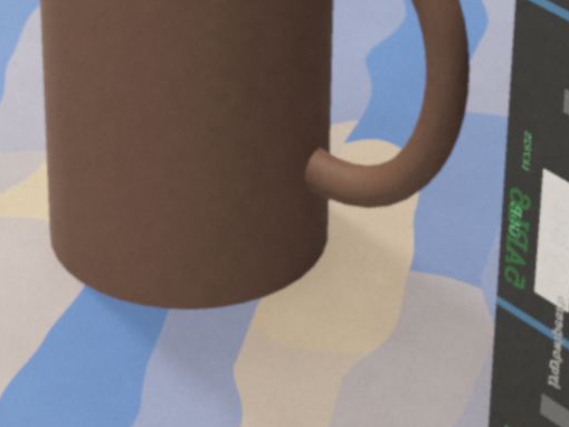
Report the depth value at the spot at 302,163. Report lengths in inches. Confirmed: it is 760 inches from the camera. It looks closer to 24.2 inches, so I'd double-check that 760 inches.
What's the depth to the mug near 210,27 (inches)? 22.9 inches.
